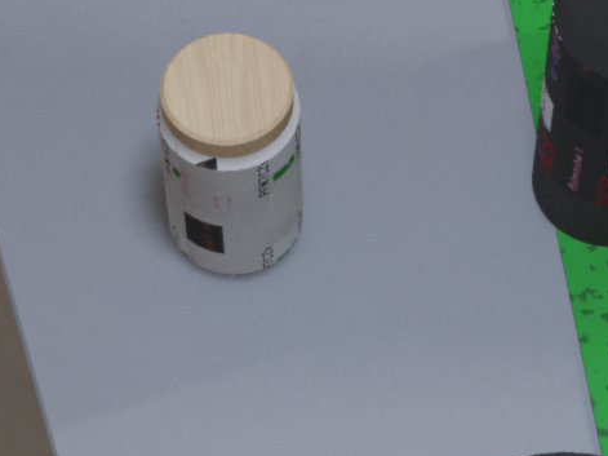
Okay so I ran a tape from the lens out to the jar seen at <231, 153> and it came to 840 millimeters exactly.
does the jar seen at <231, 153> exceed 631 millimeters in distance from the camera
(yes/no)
yes
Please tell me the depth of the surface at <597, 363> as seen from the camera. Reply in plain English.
That's 891 millimeters.
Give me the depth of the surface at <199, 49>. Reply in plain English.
852 millimeters from the camera.
